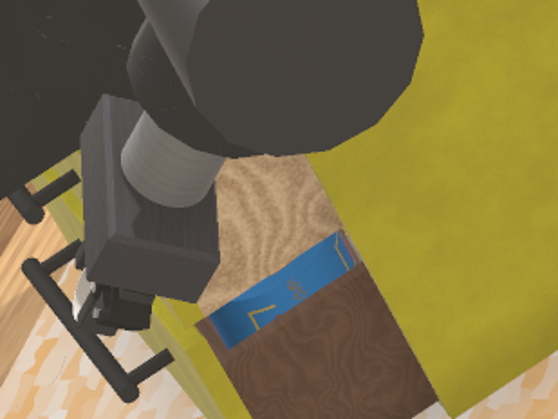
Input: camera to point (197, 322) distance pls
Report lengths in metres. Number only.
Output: 2.63
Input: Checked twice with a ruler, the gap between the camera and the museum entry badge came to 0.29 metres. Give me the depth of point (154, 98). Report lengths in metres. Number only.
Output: 2.27
